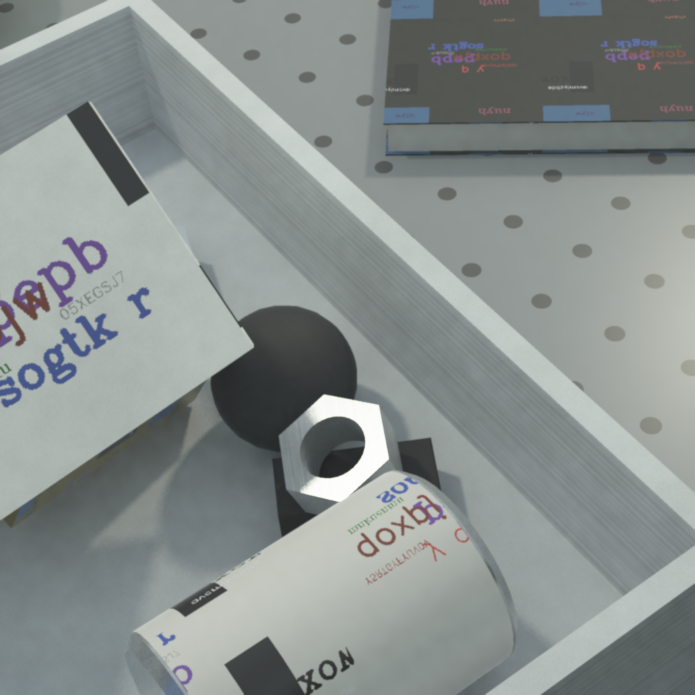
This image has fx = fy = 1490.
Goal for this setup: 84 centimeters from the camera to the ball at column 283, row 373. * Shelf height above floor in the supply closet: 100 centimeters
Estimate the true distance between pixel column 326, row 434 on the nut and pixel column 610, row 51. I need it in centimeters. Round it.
27
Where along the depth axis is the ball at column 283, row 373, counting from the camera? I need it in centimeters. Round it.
55
